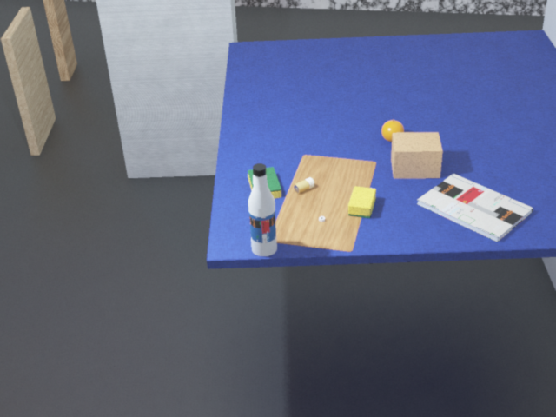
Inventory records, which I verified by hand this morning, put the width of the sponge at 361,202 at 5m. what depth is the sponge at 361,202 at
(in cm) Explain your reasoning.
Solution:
5m can't be right, so I'll go by the picture.
Physical size: about 6.0 cm
Edges: (350, 200), (374, 204)
Size in pixels = sqrt((374 - 350)^2 + (204 - 200)^2) = 24 px
Focal length: about 800 px
Depth = focal length * physical size / size in pixels = 800 * 6.0 / 24 = 200.0 cm
